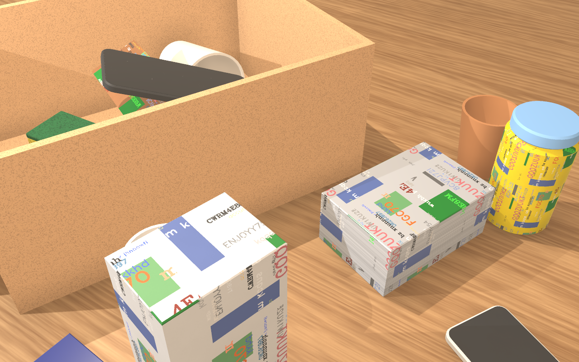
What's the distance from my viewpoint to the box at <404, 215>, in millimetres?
541
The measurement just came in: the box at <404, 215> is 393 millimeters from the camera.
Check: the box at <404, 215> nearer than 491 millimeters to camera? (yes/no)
yes
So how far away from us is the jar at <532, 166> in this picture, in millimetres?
399
